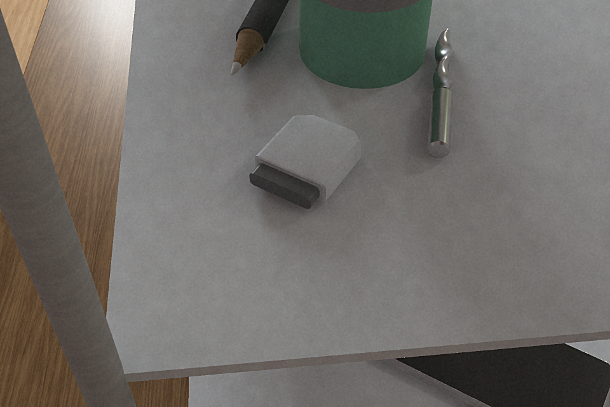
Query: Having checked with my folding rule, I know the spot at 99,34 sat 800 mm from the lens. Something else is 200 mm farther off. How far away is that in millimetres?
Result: It works out to 1000 mm.
